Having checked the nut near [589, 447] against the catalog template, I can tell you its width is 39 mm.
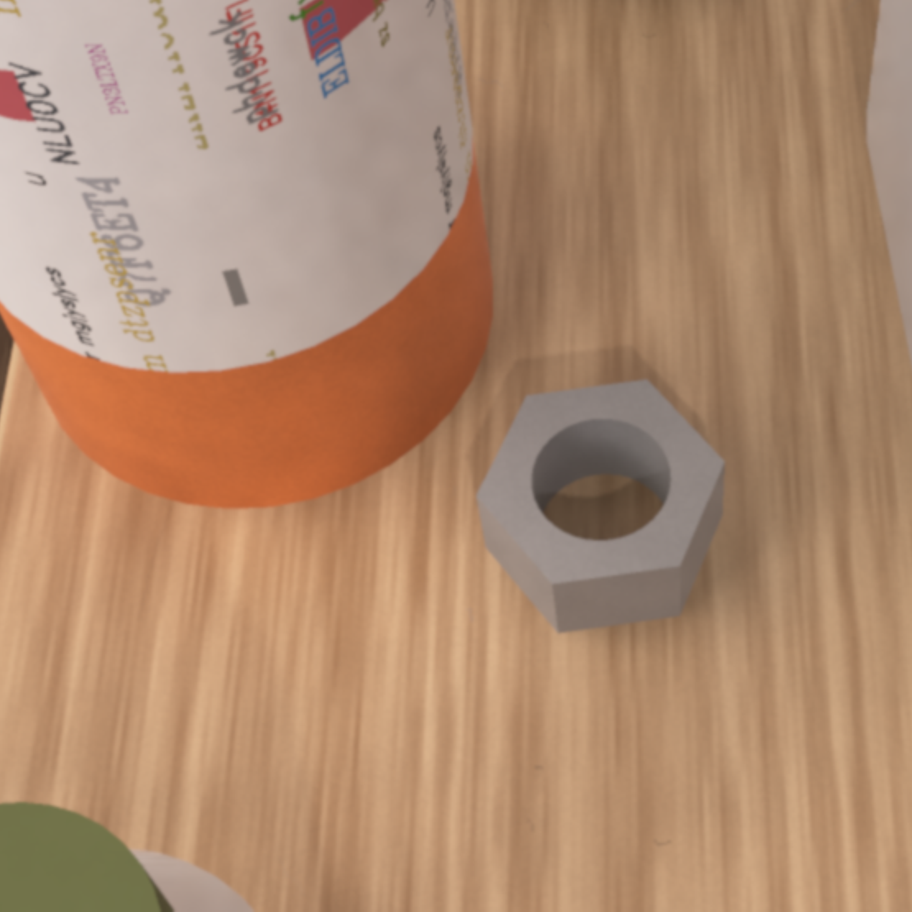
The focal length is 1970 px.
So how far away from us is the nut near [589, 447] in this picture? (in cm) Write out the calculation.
Physical span ≈ 3.9 cm (as stated)
Edges: (482, 523), (723, 488)
Span in pixels = √((723 − 482)² + (523 − 488)²) = 244 px
Depth = focal length × physical span ÷ span in pixels = 1970 × 3.9 ÷ 244 = 31.5 cm
